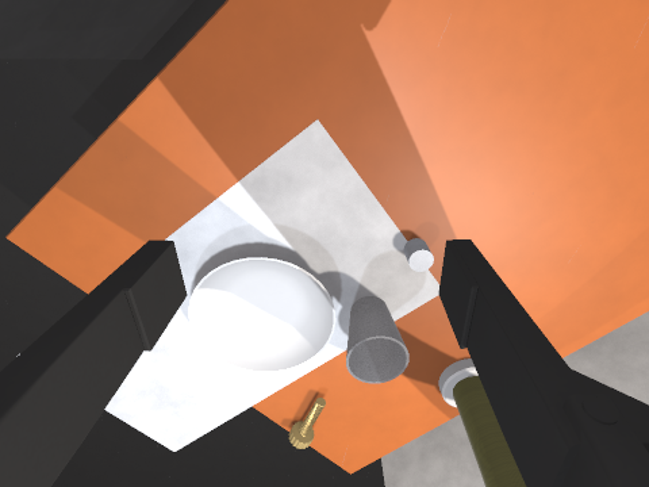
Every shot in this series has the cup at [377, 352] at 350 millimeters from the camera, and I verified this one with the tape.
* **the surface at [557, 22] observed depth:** 254 millimeters
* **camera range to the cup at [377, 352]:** 350 millimeters
